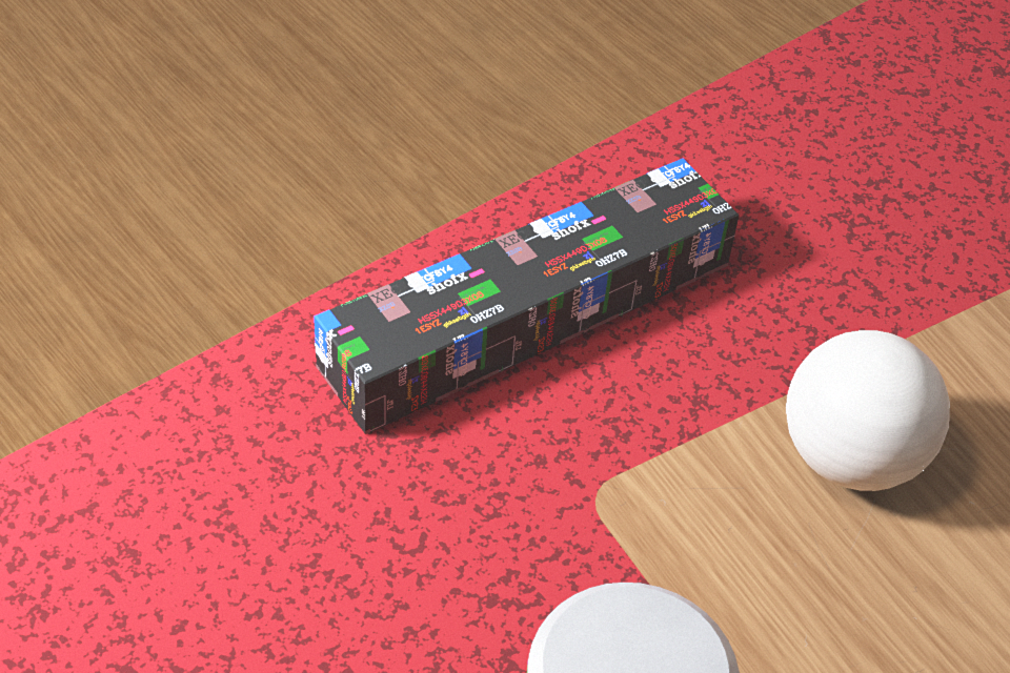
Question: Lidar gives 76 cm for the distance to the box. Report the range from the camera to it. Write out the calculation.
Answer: Distance ≈ 76.0 cm (from the question)
Answer: 76.0 cm
